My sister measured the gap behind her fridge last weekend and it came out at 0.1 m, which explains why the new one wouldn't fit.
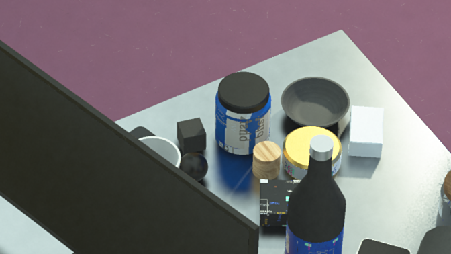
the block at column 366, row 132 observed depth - 3.1 m
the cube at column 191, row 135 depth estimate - 3.1 m
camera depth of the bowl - 3.2 m
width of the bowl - 0.1 m
